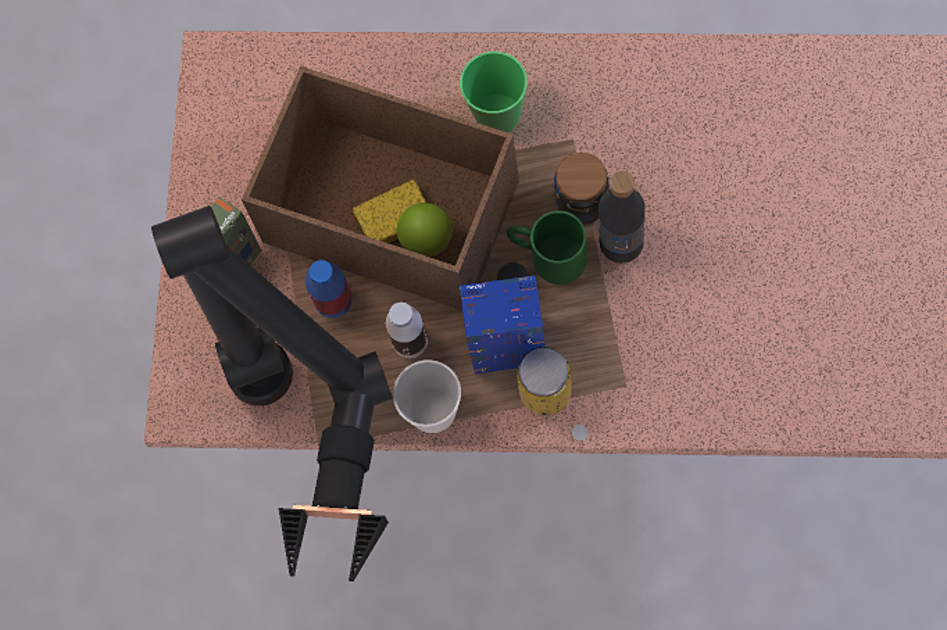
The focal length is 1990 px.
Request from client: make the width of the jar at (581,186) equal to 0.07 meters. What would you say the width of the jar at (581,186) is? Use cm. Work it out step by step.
Depth ≈ 263.0 cm
Opposite edges: (554, 176), (602, 194)
Apparent span = √((602 - 554)² + (194 - 176)²) = 51 px
True span = depth × apparent span / focal length = 263.0 × 51 / 1990 = 6.7 cm
